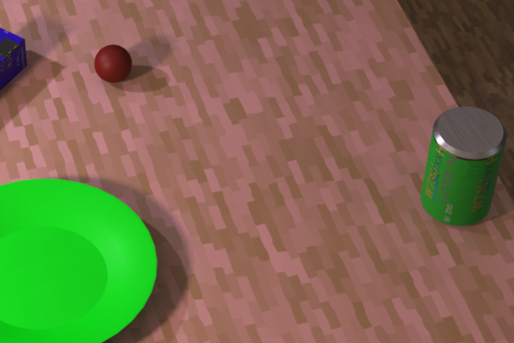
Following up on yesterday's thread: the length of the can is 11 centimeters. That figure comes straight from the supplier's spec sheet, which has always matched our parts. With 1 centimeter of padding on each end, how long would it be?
It works out to 13 centimeters.
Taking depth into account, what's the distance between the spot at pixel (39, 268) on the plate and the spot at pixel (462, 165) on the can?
From the spot at pixel (39, 268) on the plate to the spot at pixel (462, 165) on the can it is 38 centimeters.
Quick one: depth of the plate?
The plate has a depth from the camera of 139 centimeters.
